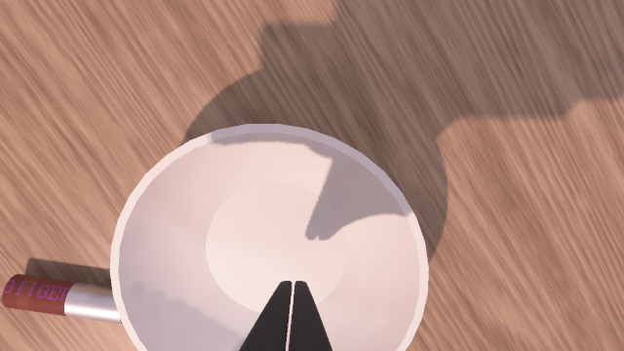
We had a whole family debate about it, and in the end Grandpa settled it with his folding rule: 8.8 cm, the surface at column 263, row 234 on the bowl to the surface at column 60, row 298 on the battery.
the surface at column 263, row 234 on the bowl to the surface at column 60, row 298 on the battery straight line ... 8.8 cm
